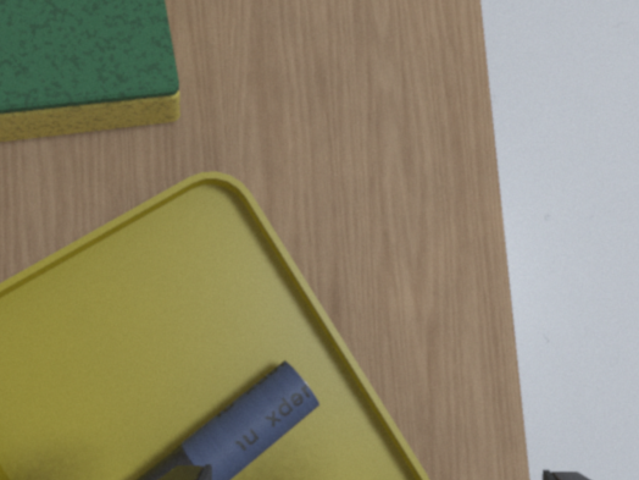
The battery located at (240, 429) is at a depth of 22 centimetres.
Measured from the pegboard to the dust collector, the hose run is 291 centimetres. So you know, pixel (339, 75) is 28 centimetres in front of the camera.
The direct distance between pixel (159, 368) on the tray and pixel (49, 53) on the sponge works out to 12 centimetres.
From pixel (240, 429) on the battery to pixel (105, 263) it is 8 centimetres.
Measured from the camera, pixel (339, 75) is 28 centimetres away.
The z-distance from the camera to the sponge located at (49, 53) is 22 centimetres.
